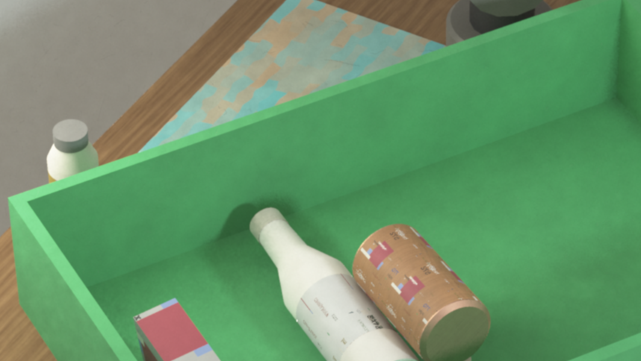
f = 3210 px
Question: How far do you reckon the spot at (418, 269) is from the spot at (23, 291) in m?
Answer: 0.35 m

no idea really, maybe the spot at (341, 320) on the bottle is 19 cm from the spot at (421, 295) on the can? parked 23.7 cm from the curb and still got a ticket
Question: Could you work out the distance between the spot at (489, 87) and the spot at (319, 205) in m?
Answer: 0.18 m

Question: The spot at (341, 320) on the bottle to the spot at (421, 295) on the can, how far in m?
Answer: 0.08 m

